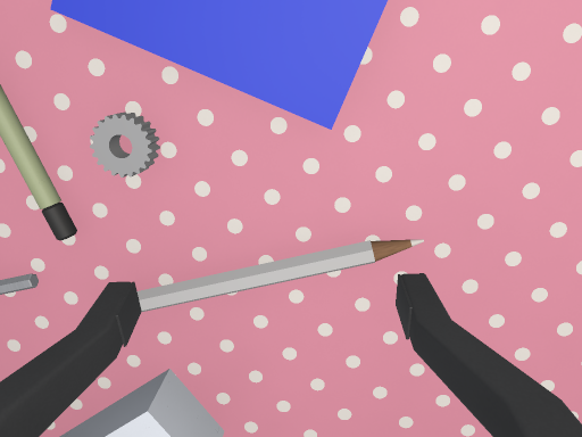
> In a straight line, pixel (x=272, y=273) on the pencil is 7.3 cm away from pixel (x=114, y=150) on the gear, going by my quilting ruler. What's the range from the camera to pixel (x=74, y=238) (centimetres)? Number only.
18.7
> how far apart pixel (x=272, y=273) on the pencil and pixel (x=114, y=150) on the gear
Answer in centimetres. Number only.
7.3
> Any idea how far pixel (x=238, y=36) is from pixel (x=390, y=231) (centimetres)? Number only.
8.8
